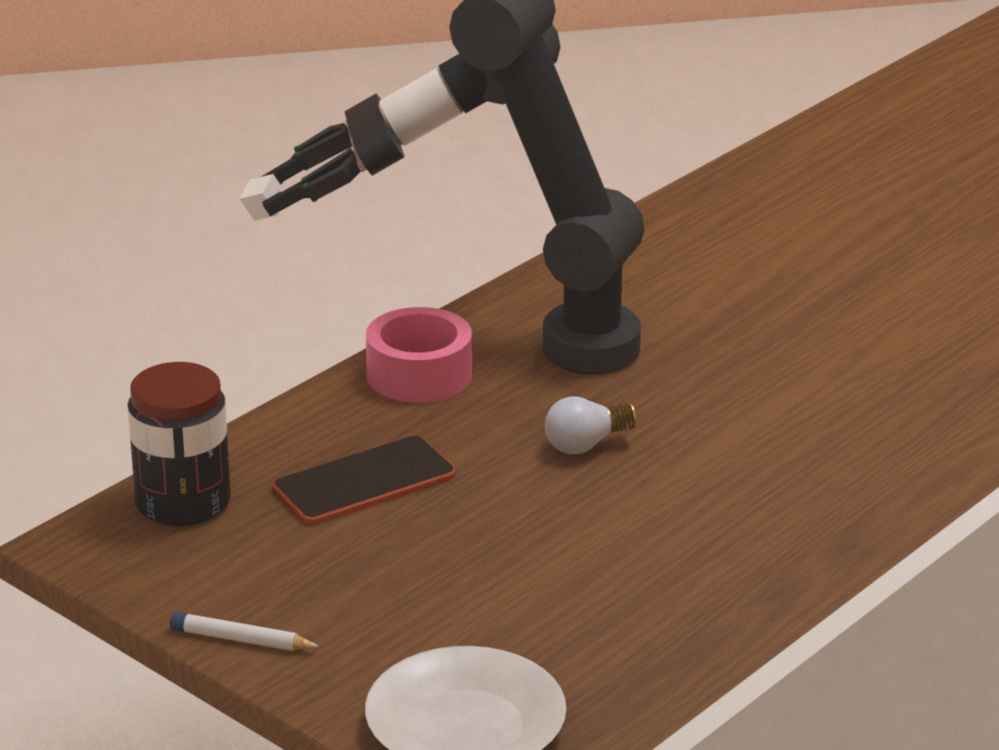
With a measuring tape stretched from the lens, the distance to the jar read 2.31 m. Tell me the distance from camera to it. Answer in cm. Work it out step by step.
Distance from the camera: about 231.0 cm (your figure)
So the depth is 231.0 cm.
